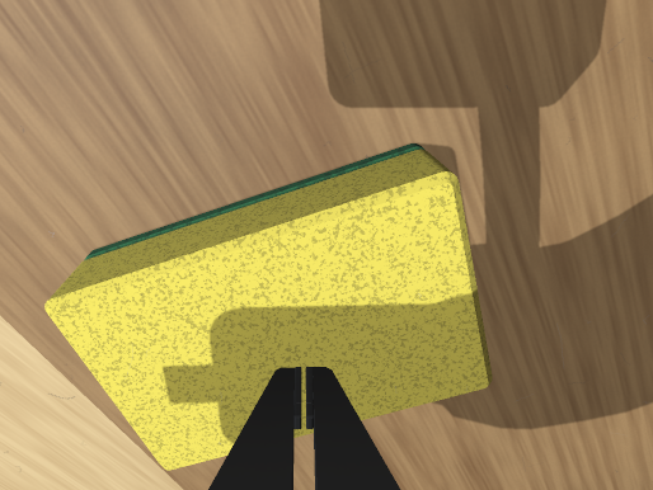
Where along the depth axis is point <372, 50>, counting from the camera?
114 mm.

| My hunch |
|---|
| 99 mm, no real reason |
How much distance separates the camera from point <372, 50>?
114 mm.

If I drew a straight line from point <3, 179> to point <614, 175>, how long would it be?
179 mm.

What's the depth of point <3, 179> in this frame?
119 mm.

